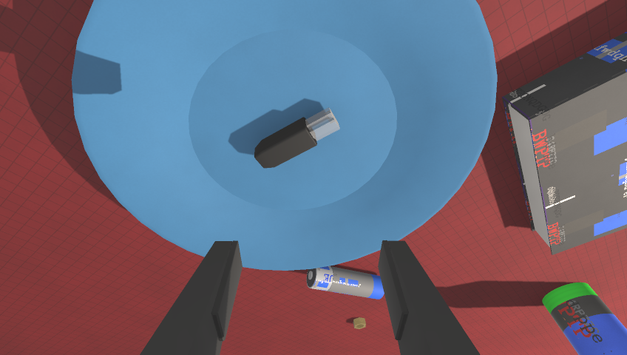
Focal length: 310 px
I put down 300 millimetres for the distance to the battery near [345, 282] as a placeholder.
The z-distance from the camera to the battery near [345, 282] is 265 millimetres.
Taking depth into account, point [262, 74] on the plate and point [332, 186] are 88 millimetres apart.
